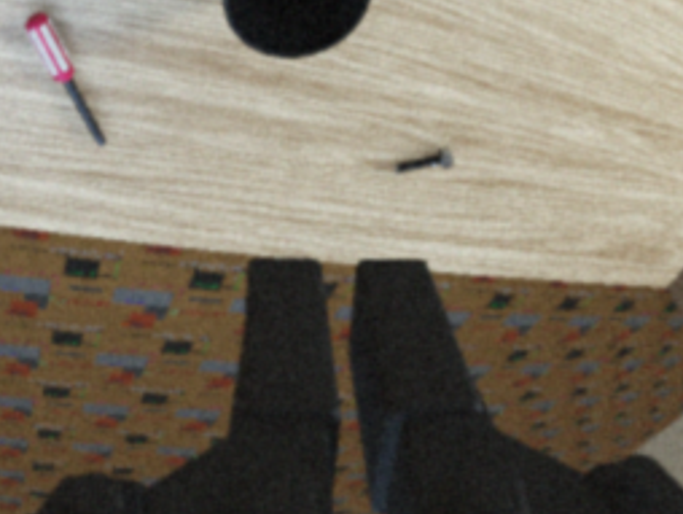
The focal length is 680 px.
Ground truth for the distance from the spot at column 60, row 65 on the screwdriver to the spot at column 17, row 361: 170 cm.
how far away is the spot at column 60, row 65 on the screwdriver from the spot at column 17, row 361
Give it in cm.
170
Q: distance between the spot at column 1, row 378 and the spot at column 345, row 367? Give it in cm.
107.8
